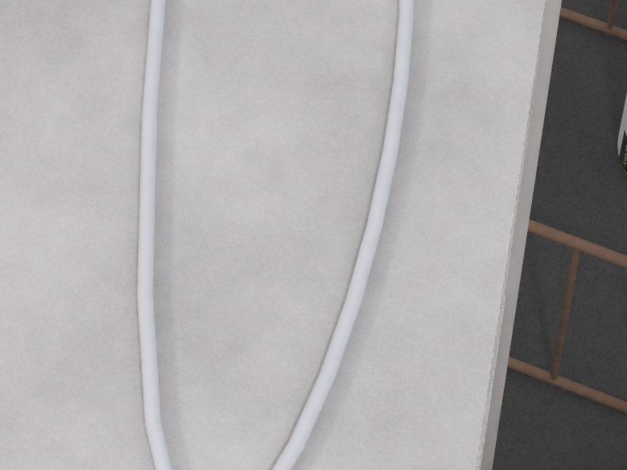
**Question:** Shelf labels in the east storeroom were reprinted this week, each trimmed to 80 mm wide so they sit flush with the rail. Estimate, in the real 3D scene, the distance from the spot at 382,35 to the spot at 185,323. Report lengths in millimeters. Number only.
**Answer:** 108

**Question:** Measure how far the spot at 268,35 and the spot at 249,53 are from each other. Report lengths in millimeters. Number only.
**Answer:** 8

